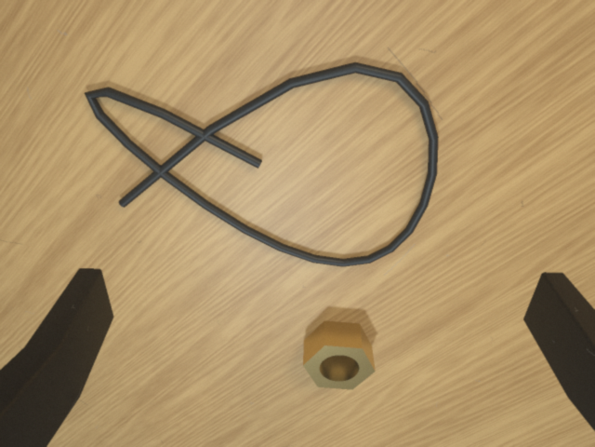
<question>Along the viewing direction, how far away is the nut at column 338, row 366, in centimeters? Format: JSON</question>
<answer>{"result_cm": 30.6}</answer>
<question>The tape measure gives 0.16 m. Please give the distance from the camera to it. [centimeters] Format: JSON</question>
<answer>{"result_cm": 16}</answer>
